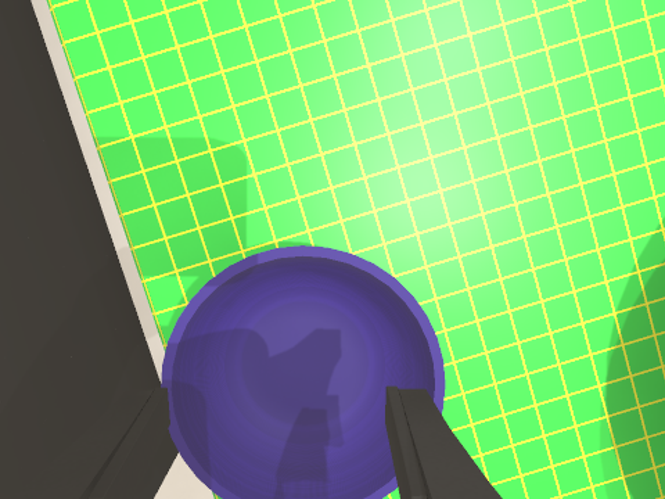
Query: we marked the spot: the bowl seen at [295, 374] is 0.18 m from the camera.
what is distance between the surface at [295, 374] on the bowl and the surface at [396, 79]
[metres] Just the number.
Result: 0.101
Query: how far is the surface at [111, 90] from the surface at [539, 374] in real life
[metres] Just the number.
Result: 0.169
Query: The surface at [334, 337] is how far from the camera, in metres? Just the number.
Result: 0.179
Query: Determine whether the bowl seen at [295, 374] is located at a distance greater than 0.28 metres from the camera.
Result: No
